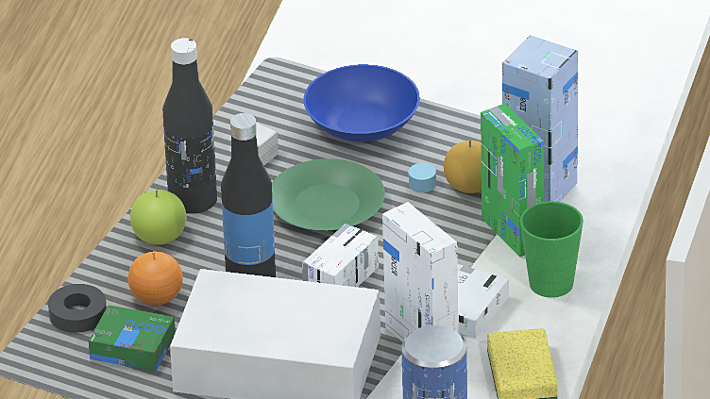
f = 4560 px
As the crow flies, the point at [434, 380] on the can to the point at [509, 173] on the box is 0.36 m.
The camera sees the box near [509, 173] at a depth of 5.42 m.
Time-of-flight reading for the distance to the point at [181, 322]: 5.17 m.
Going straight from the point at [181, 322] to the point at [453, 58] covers 0.68 m.
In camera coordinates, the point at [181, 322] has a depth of 5.17 m.
